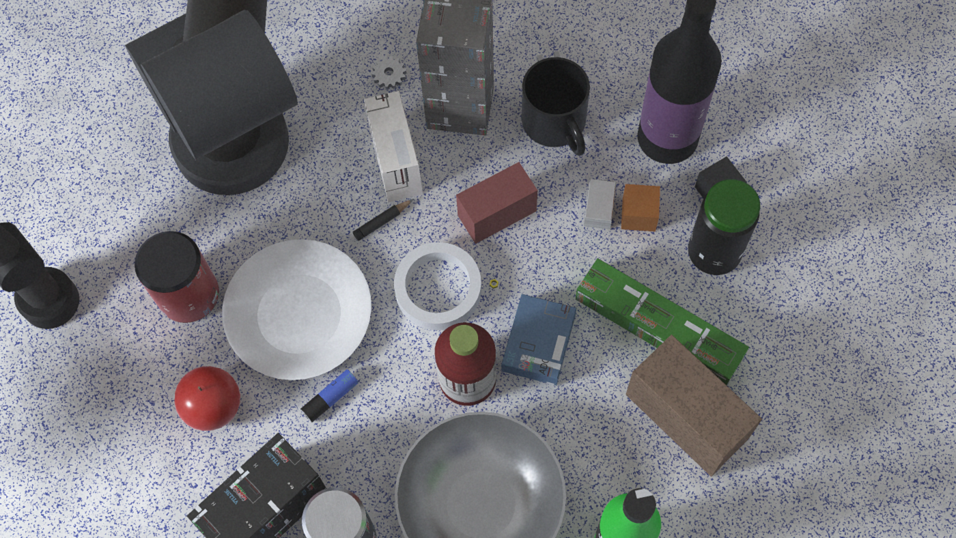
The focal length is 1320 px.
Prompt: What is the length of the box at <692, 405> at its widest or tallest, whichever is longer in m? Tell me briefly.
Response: Around 0.14 m, longest side.

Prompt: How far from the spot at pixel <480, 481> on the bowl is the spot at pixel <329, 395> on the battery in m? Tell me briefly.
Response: 0.2 m

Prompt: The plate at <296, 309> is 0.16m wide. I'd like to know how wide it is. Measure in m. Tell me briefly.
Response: 0.16 m

